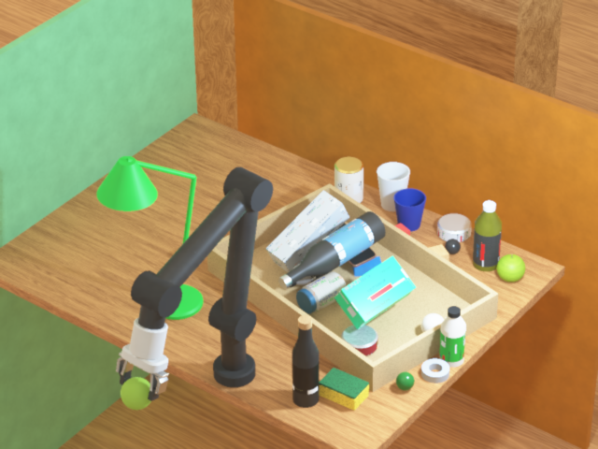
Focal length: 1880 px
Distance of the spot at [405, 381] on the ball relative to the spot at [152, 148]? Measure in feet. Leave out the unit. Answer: 3.9
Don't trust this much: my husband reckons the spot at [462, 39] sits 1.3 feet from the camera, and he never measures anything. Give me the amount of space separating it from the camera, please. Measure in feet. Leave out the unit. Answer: 18.4
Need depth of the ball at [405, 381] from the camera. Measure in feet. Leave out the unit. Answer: 13.9
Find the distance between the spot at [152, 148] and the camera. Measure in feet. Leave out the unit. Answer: 16.6
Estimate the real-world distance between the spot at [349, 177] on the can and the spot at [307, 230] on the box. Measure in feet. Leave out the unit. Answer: 0.9
